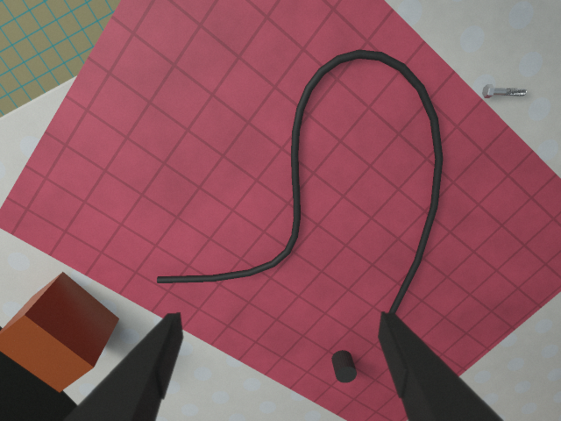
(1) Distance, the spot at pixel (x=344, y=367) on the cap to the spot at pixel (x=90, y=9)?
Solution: Close to 33.9 inches.
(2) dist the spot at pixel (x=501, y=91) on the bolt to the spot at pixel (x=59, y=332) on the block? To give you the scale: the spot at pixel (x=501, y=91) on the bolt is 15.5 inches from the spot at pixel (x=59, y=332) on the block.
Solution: It's 15.5 inches.
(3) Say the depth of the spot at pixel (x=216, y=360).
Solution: The camera is 15.3 inches from the spot at pixel (x=216, y=360).
